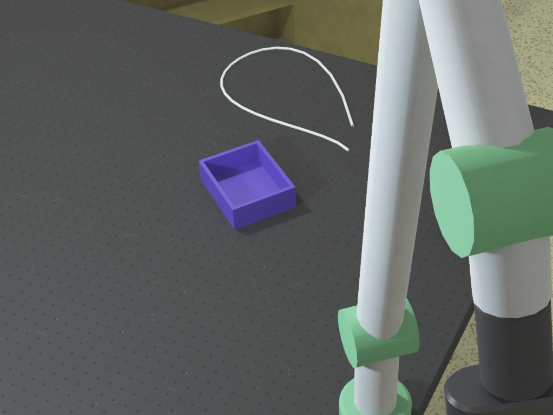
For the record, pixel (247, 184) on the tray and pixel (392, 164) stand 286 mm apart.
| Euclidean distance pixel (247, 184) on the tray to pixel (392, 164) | 286 mm |
